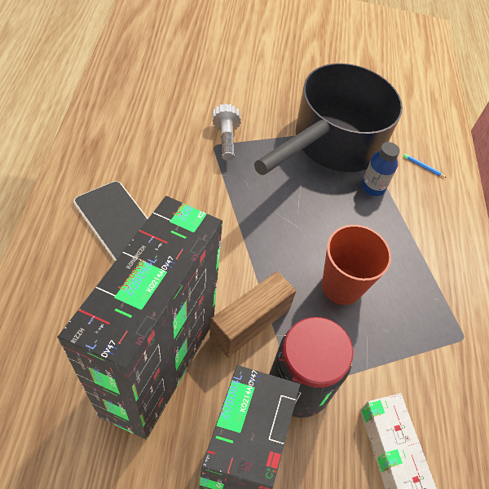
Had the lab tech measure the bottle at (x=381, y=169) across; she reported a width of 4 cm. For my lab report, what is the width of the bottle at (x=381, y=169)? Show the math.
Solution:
Actual size: about 4.0 cm (your figure)
So the width is 4.0 cm.
